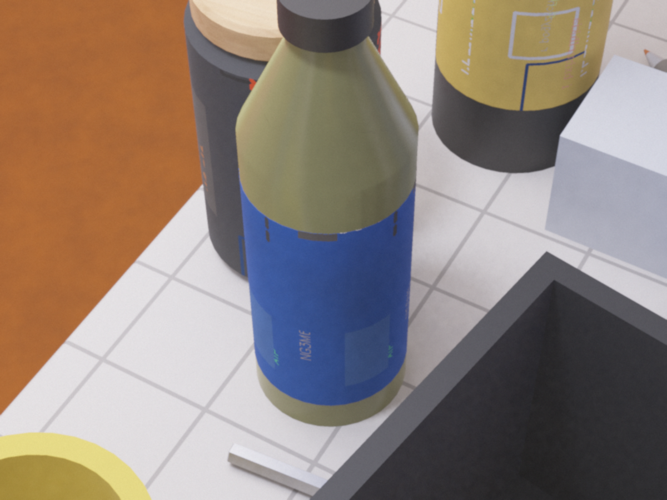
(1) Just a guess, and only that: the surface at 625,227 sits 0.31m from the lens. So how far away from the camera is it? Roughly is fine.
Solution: That's 0.58m.
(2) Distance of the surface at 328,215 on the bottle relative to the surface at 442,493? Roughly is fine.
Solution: They're about 0.1m apart.
